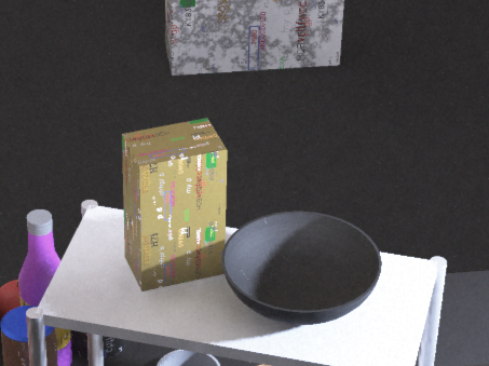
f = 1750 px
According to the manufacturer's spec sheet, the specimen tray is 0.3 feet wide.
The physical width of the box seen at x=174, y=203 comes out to 0.4 feet.
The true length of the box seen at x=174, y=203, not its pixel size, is 0.6 feet.
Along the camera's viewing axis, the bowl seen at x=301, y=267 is 6.2 feet out.
